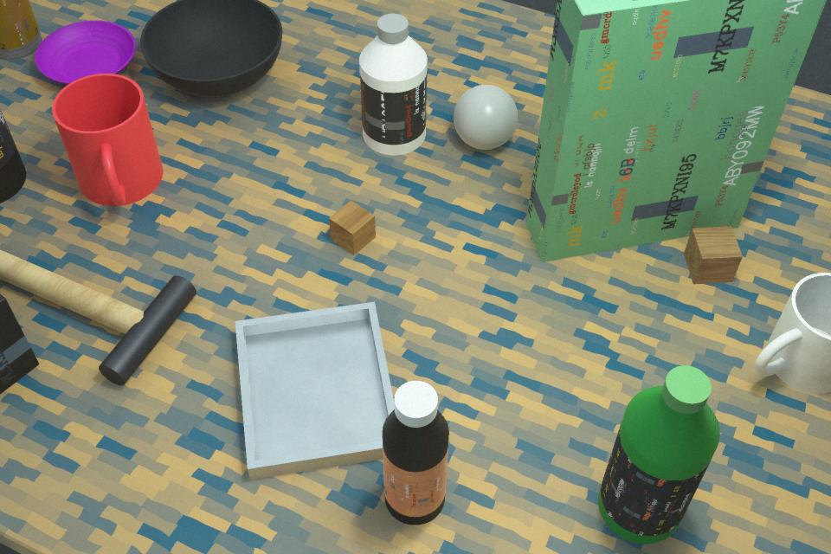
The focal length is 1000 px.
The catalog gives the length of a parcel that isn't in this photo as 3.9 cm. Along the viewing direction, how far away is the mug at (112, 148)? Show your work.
Real size ≈ 13.0 cm
Opposite edges: (88, 75), (130, 203)
Size in the image = sqrt((130 - 88)^2 + (203 - 75)^2) = 135 px
Depth = focal length * real size / size in the image = 1000 * 13.0 / 135 = 96.3 cm
